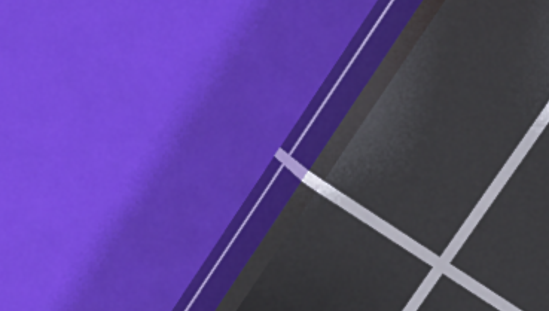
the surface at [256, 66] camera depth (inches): 34.8
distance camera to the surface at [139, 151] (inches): 34.6
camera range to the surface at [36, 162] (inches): 34.1
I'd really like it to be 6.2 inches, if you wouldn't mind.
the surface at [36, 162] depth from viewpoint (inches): 34.1
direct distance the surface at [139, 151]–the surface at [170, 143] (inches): 1.2
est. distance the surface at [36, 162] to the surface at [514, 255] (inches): 30.7
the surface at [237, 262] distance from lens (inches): 5.2
